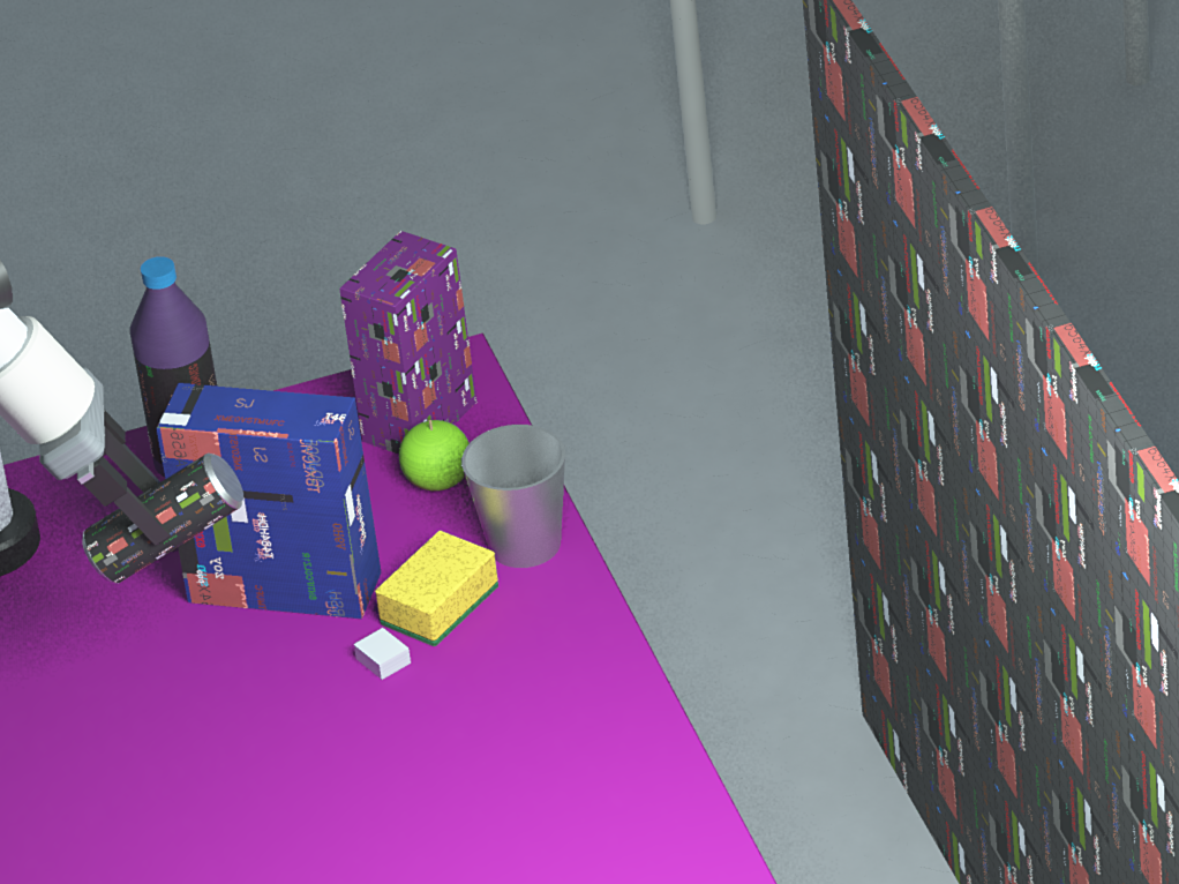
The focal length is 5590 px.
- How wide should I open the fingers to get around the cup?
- 0.08 metres
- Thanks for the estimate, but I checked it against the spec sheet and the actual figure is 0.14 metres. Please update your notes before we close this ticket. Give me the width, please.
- 0.14 metres
